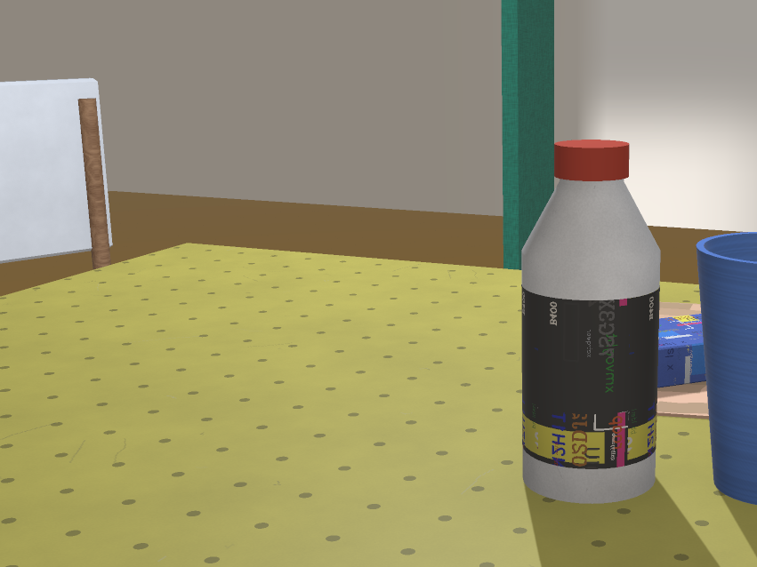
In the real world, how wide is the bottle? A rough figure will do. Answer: about 6 centimetres
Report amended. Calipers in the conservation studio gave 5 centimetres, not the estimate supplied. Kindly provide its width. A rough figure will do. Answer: 5 centimetres
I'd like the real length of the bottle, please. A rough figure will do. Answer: about 13 centimetres
